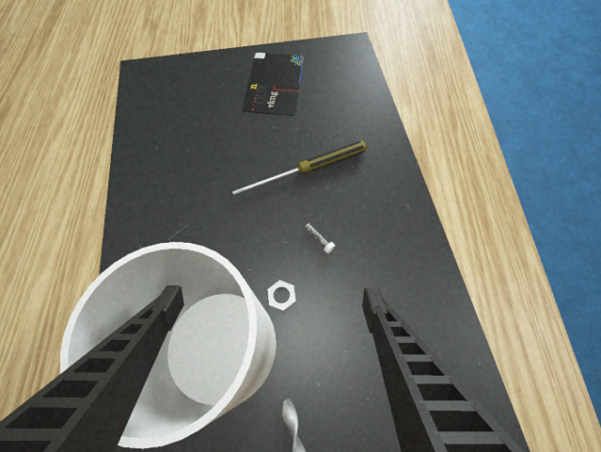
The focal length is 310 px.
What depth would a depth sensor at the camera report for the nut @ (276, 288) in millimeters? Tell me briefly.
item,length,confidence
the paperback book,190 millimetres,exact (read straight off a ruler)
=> 229 millimetres or so.
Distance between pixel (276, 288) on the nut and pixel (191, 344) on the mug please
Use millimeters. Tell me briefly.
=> approx 71 millimetres
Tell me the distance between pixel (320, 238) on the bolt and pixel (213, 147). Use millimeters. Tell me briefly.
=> About 137 millimetres.
